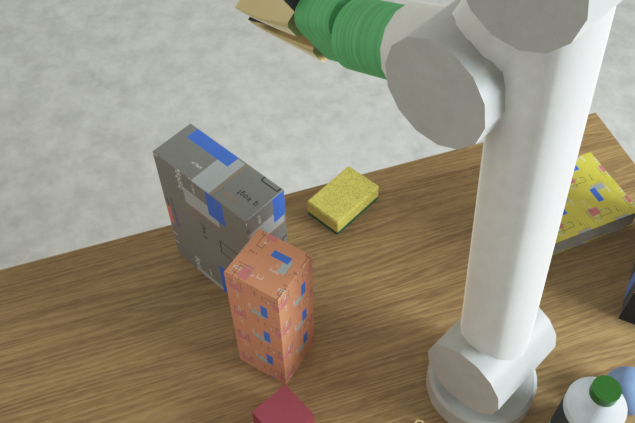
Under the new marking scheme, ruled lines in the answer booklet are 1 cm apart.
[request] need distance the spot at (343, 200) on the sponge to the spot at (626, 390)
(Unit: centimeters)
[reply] 43.4 cm.
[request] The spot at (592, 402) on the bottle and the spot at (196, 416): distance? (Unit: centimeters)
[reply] 45 cm.
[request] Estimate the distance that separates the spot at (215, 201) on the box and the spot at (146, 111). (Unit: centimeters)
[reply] 155.2 cm.
